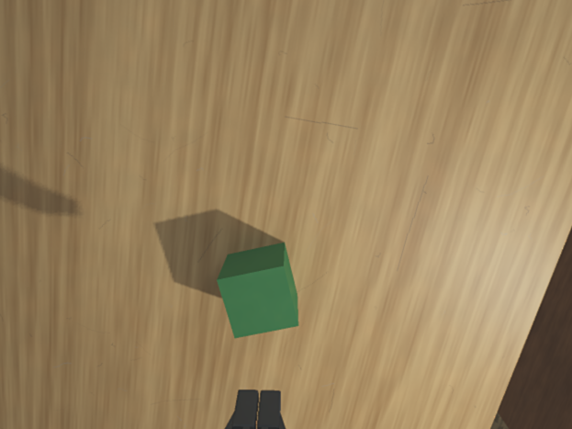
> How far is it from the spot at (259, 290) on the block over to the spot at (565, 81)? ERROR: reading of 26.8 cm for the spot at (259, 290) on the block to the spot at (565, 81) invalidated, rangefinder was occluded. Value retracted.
20.9 cm
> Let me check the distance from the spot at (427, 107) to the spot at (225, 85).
11.8 cm
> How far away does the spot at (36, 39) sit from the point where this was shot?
21.7 cm
